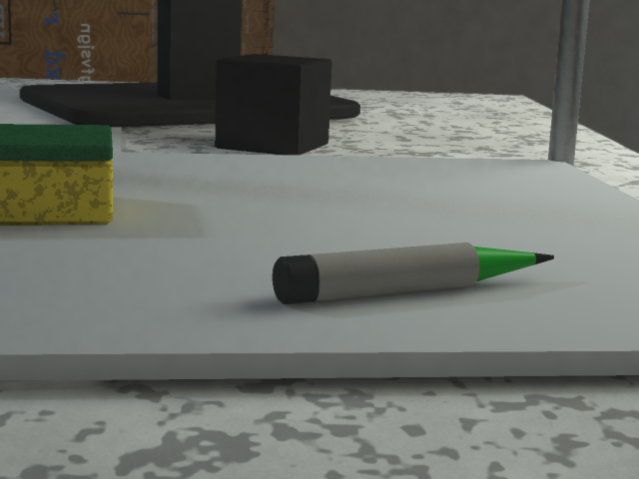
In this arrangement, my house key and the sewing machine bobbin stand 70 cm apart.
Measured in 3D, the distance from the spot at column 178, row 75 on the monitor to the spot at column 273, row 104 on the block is 16.4 cm.
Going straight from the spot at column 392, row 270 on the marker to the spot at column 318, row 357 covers 5.6 cm.
